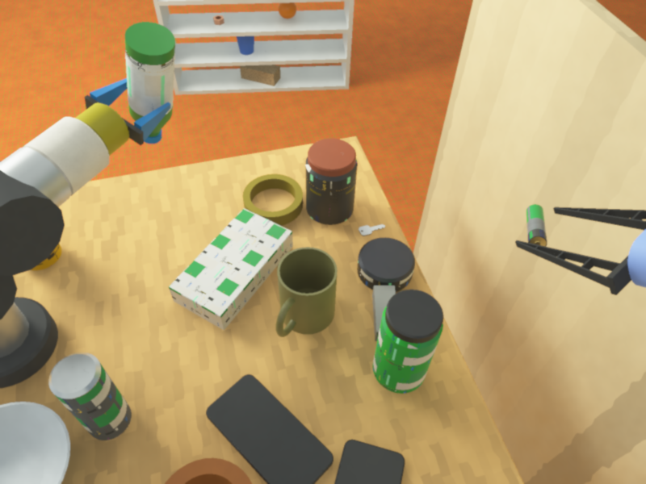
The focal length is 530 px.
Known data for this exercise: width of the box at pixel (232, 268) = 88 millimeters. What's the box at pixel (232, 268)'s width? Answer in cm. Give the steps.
Actual size ≈ 8.8 cm (from the question)
So the width is 8.8 cm.
